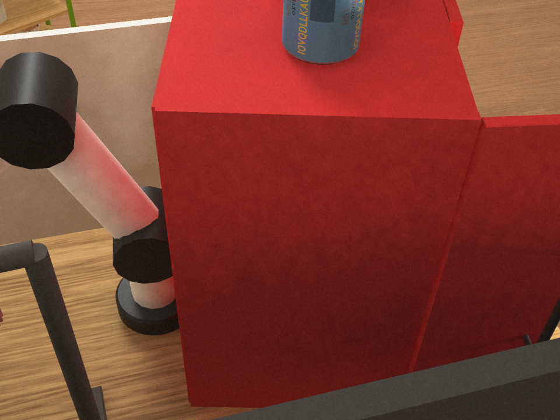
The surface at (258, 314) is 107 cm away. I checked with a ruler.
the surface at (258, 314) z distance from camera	107 cm.
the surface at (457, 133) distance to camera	82 cm.
